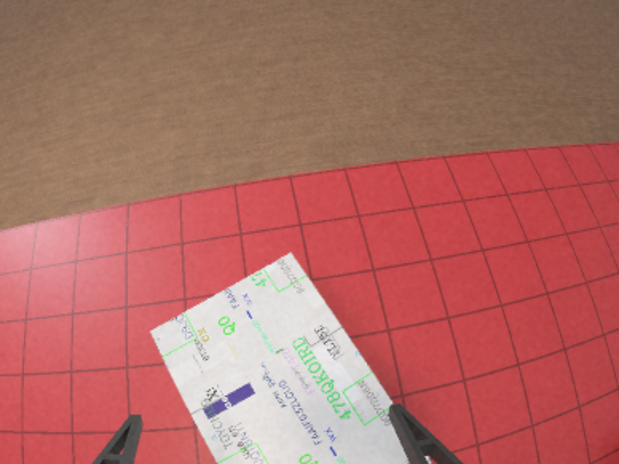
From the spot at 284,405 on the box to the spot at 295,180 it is 189 millimeters.
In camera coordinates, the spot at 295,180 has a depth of 354 millimeters.
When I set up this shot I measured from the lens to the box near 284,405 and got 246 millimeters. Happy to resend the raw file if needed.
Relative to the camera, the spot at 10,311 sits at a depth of 292 millimeters.
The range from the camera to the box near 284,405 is 246 millimeters.
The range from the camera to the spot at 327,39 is 1749 millimeters.
